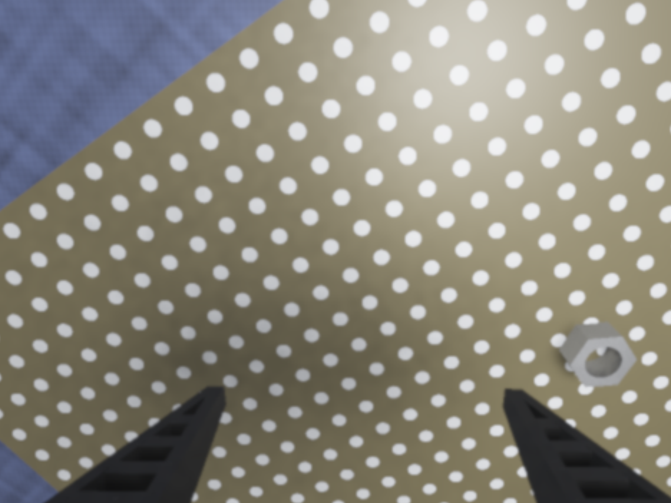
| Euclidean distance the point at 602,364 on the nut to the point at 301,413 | 11 cm |
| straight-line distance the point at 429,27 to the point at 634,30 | 6 cm |
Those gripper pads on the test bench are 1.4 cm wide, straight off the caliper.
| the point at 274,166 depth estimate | 15 cm |
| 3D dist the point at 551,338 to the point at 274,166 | 11 cm |
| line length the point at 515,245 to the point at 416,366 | 6 cm |
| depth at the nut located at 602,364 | 17 cm |
